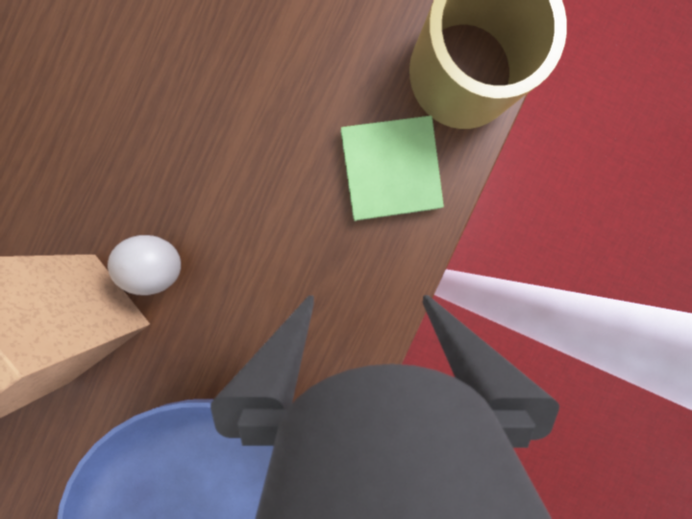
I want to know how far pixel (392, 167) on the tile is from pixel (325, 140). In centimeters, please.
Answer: 5.8
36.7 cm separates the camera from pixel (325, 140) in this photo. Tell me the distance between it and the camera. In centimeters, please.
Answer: 36.7
